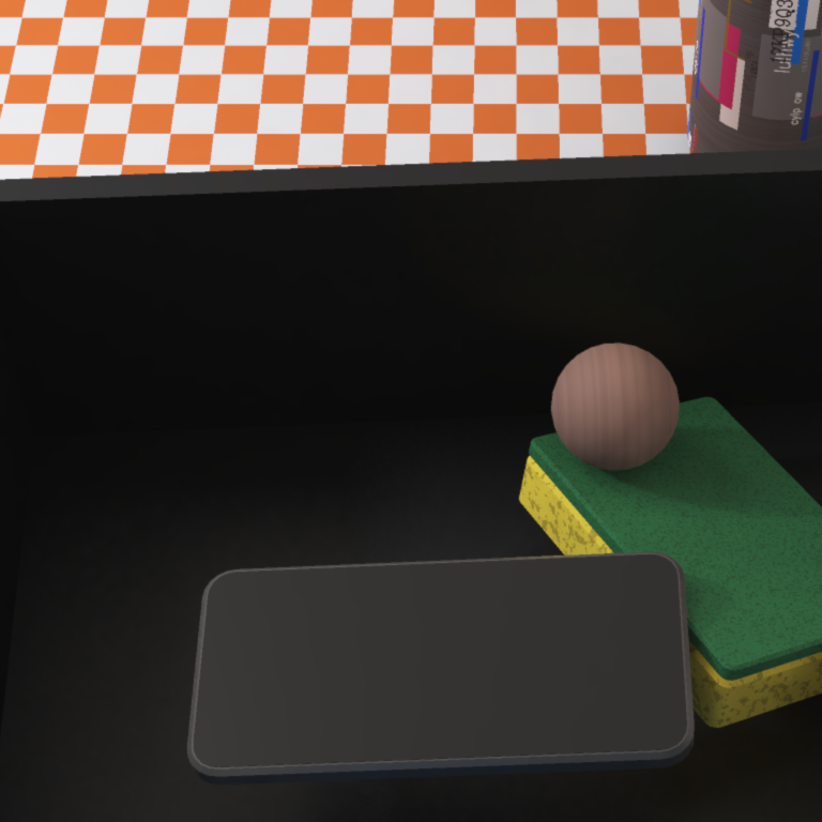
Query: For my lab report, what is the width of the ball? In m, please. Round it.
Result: 0.04 meters
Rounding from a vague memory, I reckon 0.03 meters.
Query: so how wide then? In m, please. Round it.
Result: 0.04 meters
